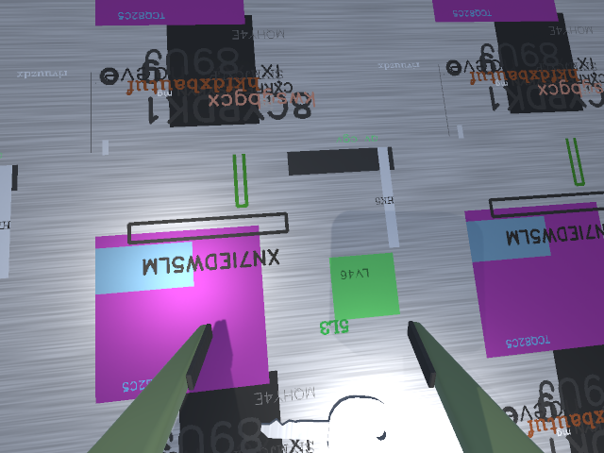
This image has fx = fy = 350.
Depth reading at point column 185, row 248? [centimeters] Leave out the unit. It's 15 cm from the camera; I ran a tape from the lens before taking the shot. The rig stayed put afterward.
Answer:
15
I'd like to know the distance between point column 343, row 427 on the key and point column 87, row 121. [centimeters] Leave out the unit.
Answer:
17.1
